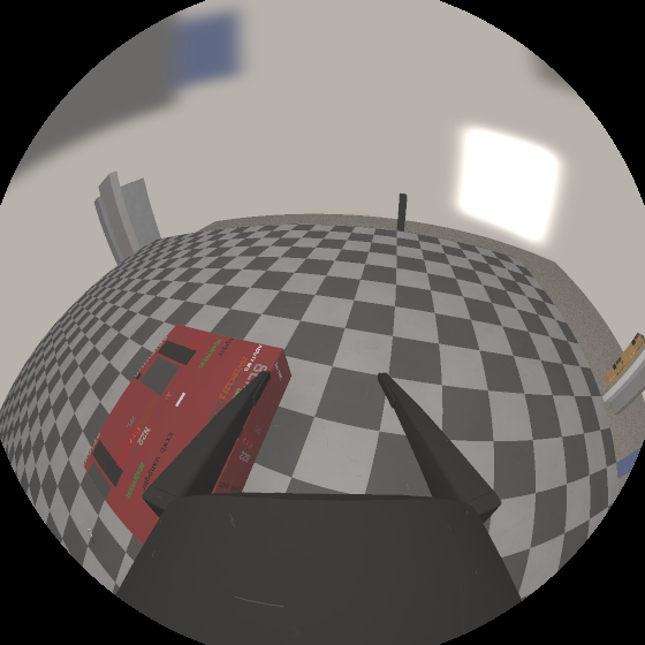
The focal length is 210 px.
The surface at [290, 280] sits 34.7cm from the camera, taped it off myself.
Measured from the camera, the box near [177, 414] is 13.1cm away.
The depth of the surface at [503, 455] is 11.7cm.
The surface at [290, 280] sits 34.7cm from the camera.
